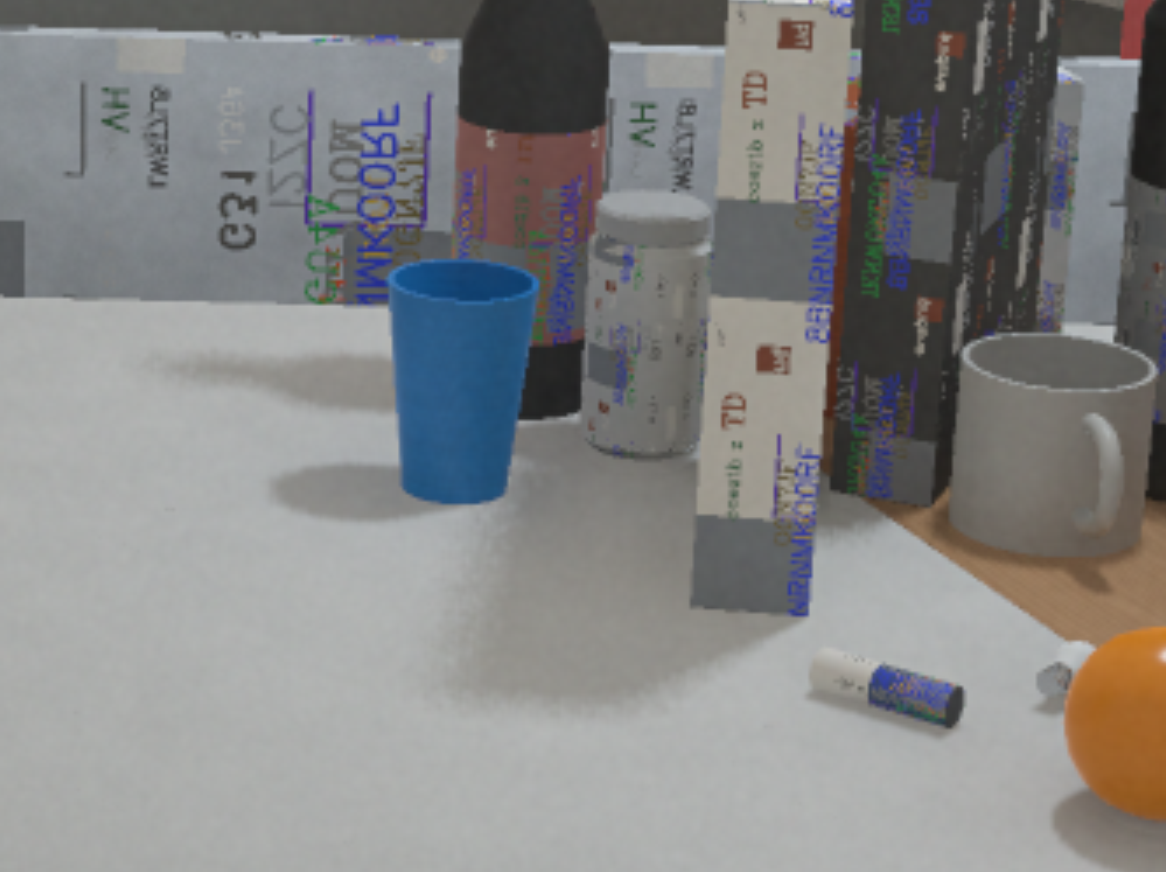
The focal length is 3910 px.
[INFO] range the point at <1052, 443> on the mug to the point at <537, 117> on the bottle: 0.31 m
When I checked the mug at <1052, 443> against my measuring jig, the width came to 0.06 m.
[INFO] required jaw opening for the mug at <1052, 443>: 0.06 m
